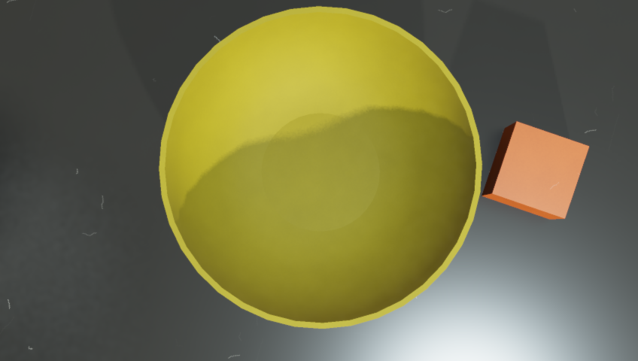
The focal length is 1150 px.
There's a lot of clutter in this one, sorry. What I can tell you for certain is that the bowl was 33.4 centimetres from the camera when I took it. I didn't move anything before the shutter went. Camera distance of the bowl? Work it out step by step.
Distance ≈ 33.4 cm (given)
So the depth is 33.4 cm.
